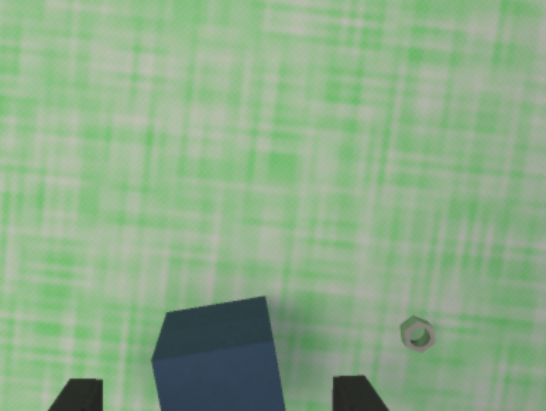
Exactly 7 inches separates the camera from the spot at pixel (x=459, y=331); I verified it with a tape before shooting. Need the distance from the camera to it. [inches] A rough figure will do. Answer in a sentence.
No need to estimate: it's 7 inches.

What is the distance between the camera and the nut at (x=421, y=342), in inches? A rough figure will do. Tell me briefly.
Depth: 7 inches.

